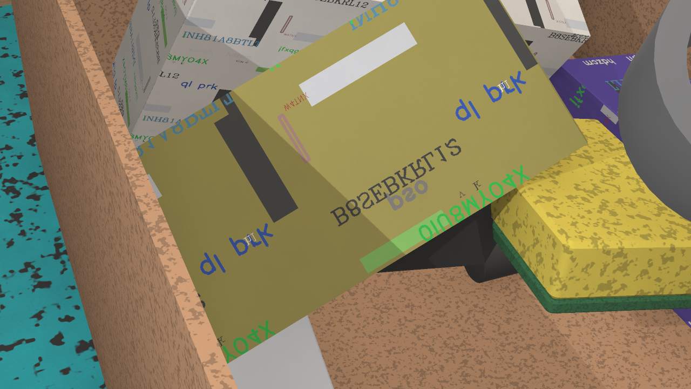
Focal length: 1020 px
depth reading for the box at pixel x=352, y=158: 403 mm
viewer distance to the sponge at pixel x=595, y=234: 384 mm
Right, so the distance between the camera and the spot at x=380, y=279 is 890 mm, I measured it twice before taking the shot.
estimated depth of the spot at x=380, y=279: 890 mm
